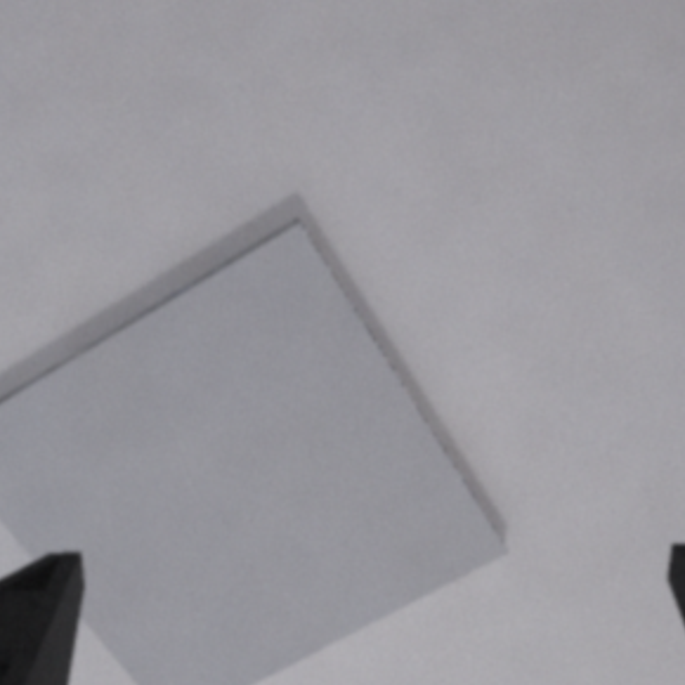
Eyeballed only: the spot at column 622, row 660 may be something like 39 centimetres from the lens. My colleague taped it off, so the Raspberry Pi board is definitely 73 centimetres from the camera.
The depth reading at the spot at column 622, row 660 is 25 centimetres.
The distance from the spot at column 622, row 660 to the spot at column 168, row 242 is 13 centimetres.
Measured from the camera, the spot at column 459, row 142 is 20 centimetres away.
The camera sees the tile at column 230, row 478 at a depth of 22 centimetres.
